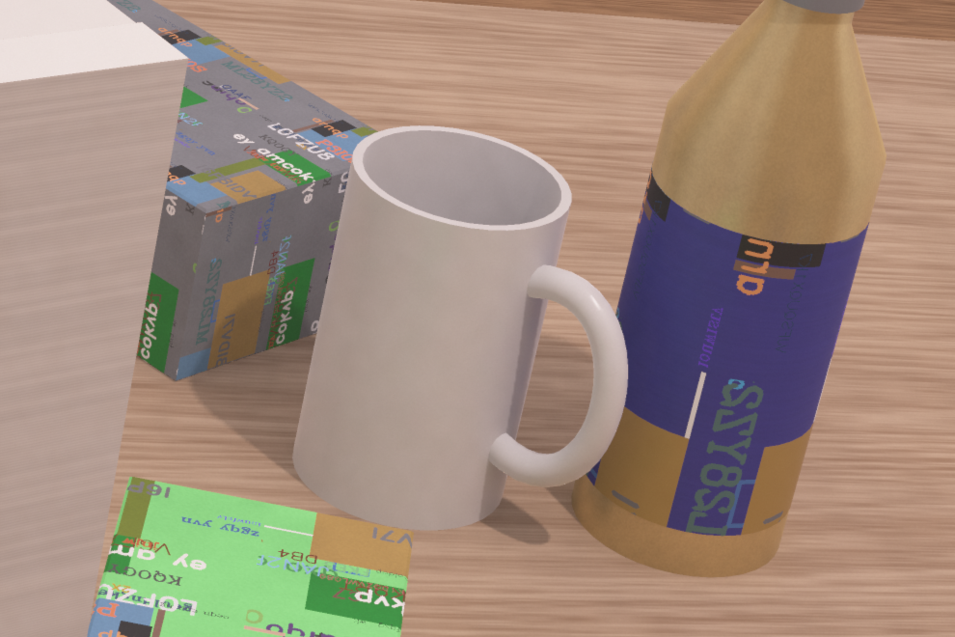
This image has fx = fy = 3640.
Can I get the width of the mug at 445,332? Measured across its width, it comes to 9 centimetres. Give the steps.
Physical size ≈ 9.0 cm, as given
So the width is 9.0 cm.
